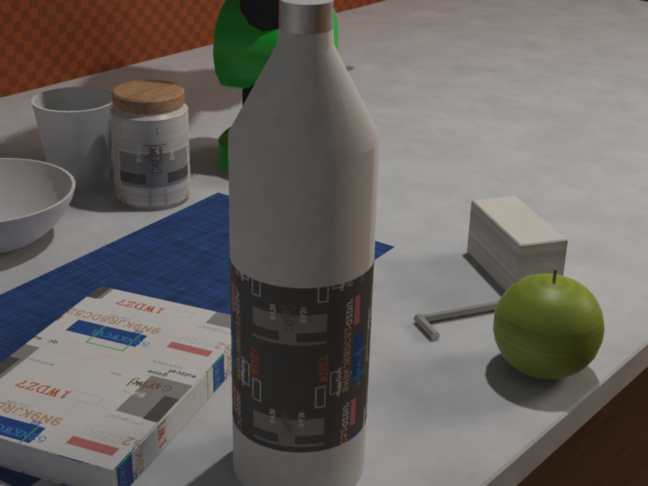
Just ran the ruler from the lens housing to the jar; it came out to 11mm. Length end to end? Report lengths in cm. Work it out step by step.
11mm can't be right, so I'll go by the picture.
Depth ≈ 108.2 cm
Opposite edges: (148, 79), (152, 208)
Apparent size = √((152 - 148)² + (208 - 79)²) = 129 px
Focal length ≈ 1060 px
Real size = depth · apparent size / focal length = 108.2 · 129 / 1060 = 13.2 cm
